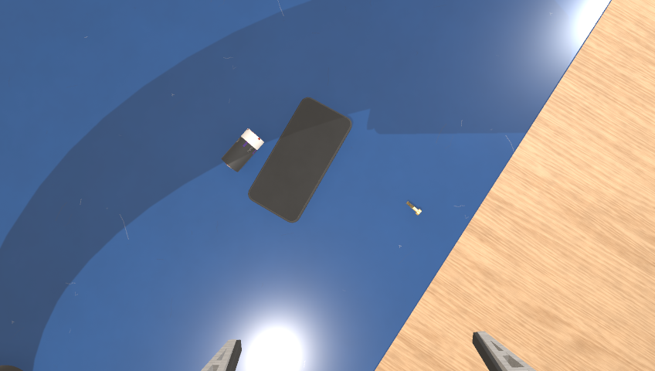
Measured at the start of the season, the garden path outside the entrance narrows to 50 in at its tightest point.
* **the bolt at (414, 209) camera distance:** 17 in
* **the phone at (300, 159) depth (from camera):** 17 in
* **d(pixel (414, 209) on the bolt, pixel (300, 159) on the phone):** 6 in
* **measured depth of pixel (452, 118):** 17 in
